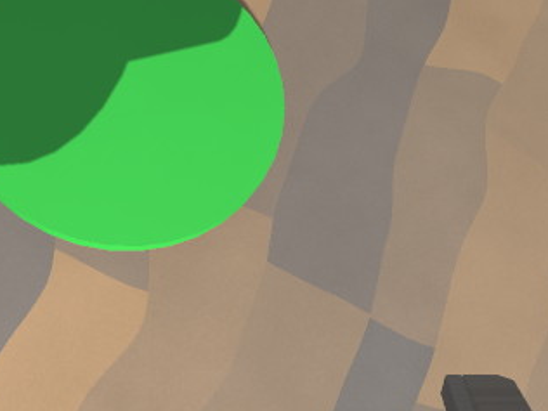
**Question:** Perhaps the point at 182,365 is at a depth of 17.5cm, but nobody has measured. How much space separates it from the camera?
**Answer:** 17.6cm.

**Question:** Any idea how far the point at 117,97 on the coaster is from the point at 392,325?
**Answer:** 9.2cm.

